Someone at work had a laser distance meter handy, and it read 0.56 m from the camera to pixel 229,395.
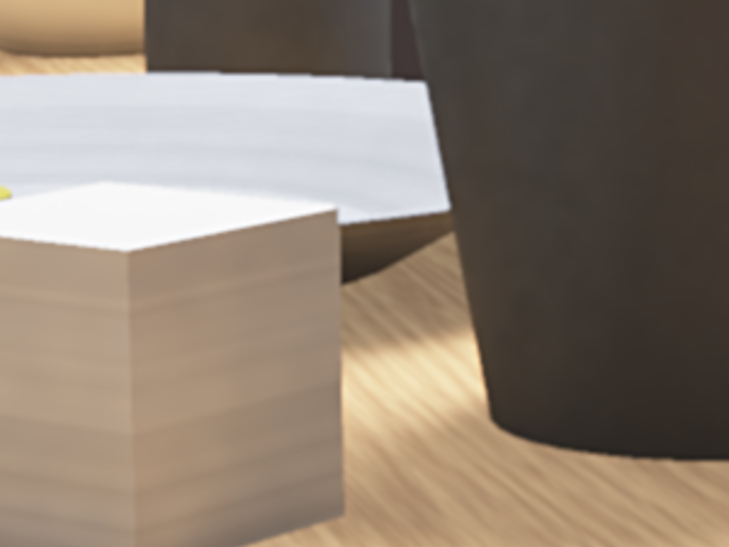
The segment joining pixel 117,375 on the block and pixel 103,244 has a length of 0.02 m.
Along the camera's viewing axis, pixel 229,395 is 0.56 m out.
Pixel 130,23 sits 1.26 m from the camera.
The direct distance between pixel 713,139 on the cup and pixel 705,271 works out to 0.023 m.
